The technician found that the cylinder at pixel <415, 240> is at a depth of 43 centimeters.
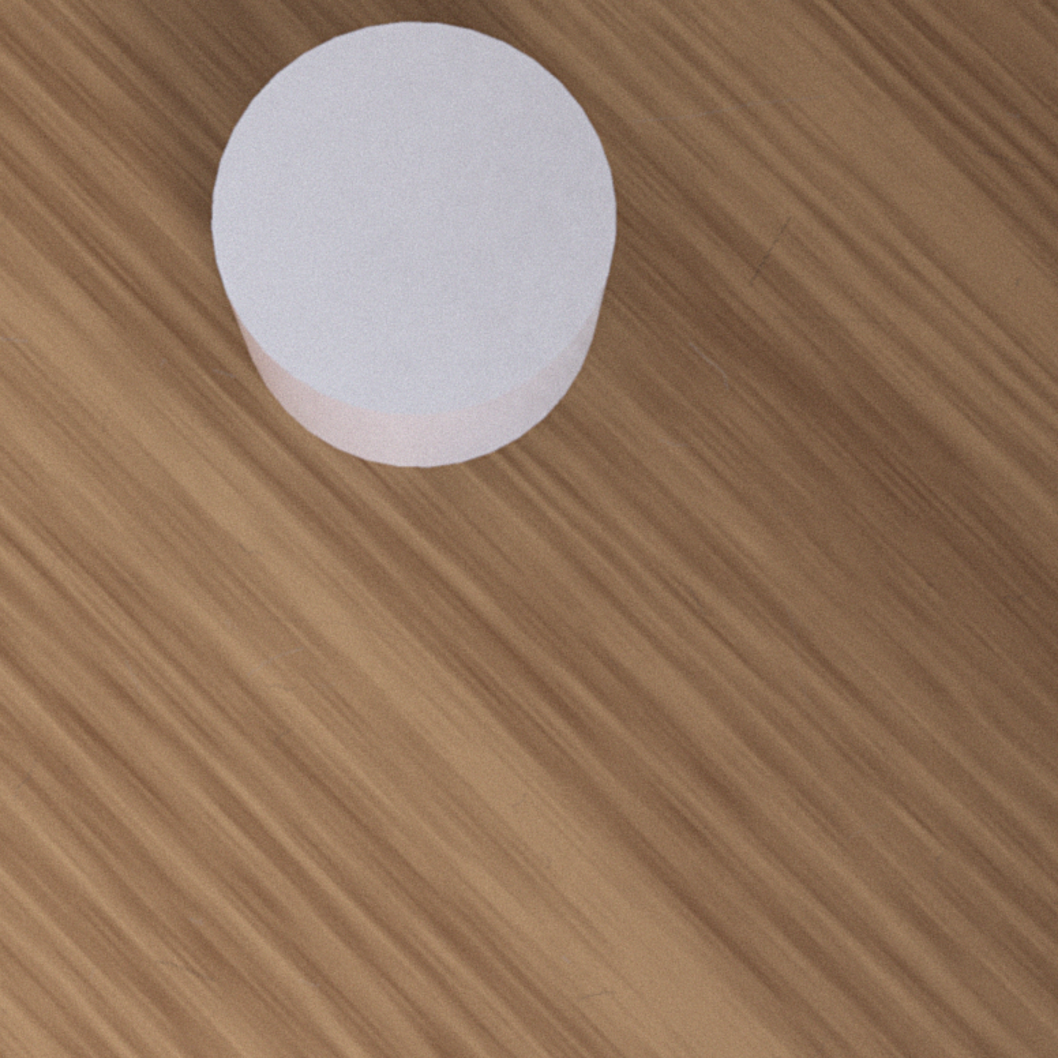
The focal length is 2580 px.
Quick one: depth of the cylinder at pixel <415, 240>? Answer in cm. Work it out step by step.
Depth = 43.0 cm (your figure)
Answer: 43.0 cm
